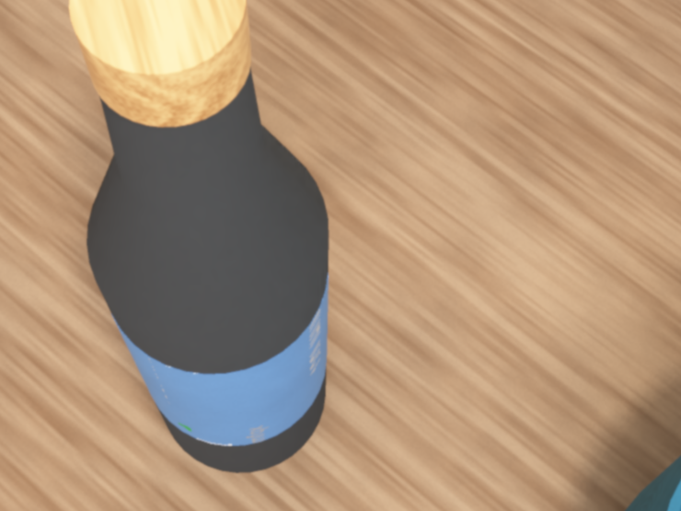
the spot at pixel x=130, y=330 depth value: 272 mm.
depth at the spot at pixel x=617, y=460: 391 mm.
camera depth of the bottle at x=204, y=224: 231 mm.
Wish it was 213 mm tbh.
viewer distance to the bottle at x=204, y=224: 231 mm.
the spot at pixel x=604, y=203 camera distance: 432 mm.
